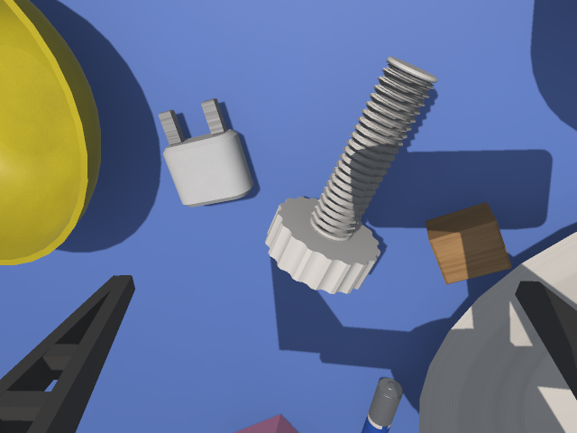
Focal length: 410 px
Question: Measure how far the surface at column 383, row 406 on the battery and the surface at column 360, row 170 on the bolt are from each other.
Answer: 14.6 centimeters

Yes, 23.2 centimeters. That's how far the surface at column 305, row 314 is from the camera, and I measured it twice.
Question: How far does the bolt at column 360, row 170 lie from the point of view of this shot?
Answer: 15.5 centimeters

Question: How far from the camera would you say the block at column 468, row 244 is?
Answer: 17.1 centimeters

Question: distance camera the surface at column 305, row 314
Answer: 23.2 centimeters

